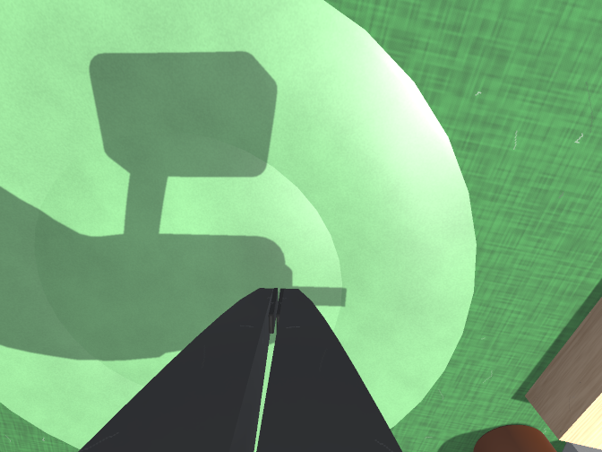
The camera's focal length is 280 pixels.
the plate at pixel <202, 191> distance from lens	4.7 in
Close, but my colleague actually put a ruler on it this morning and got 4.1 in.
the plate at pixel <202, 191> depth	4.1 in
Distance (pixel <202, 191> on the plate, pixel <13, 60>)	2.6 in
